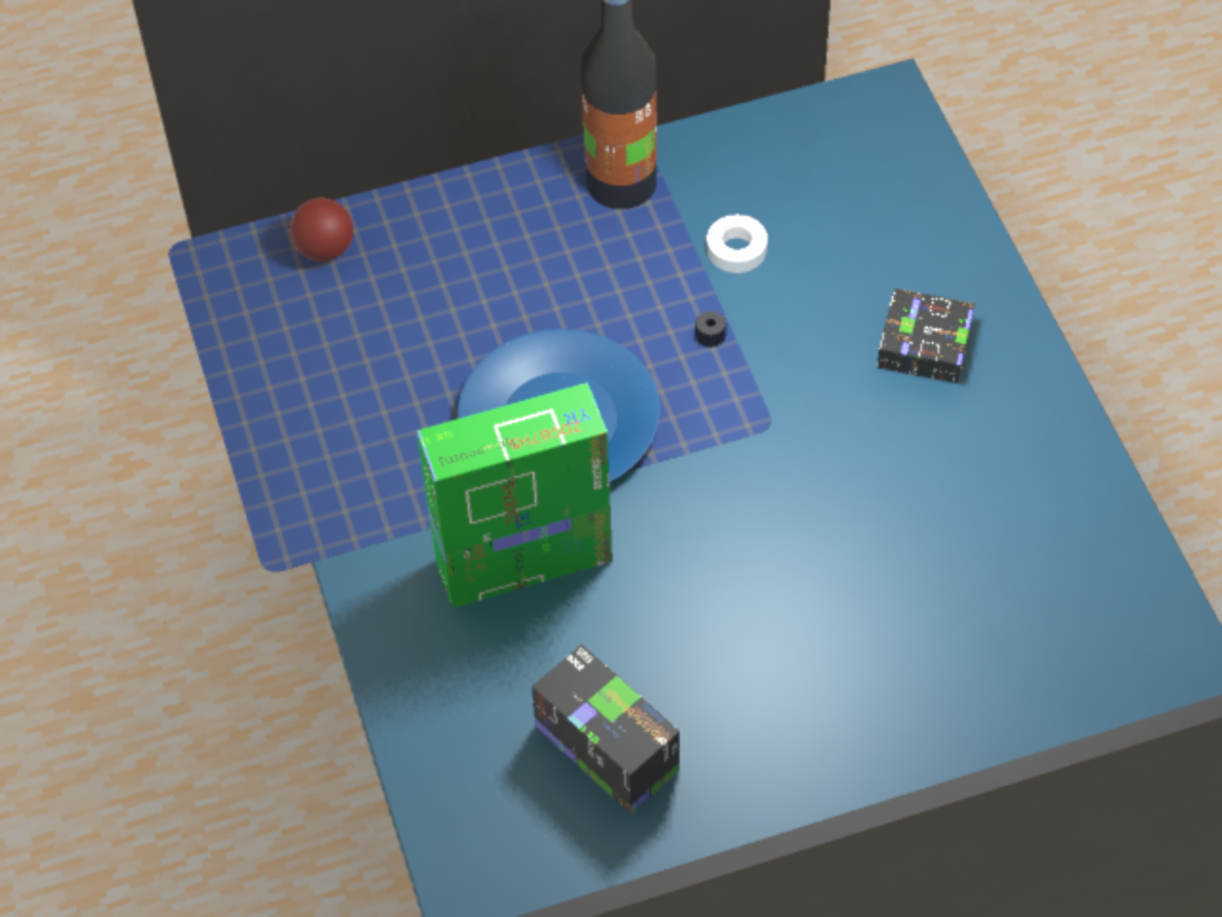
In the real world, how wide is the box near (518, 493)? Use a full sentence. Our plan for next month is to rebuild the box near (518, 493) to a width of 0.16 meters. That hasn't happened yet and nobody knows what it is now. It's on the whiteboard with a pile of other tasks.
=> Width-wise, the box near (518, 493) comes in at 0.17 meters.
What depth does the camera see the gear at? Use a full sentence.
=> The depth of the gear is 2.58 meters.
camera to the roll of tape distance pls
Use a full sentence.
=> The scene depth at the roll of tape is 2.67 meters.
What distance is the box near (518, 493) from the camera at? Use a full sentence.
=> The box near (518, 493) sits 2.31 meters from the camera.
